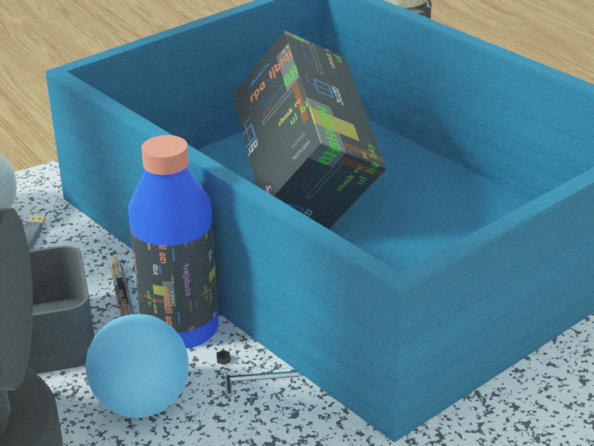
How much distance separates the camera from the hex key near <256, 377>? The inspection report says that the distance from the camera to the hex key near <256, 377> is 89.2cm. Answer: 89.2cm.
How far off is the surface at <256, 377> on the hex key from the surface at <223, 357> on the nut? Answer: 3.8cm.
